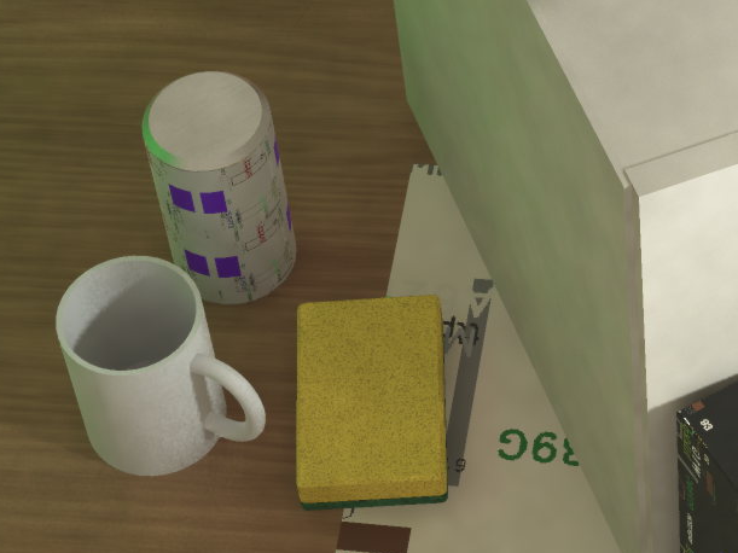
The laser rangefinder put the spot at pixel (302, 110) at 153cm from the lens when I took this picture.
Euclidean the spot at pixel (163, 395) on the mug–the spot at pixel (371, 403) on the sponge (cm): 10
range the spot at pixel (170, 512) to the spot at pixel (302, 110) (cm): 24
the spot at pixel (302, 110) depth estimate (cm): 153
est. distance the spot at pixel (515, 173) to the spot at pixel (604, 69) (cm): 17
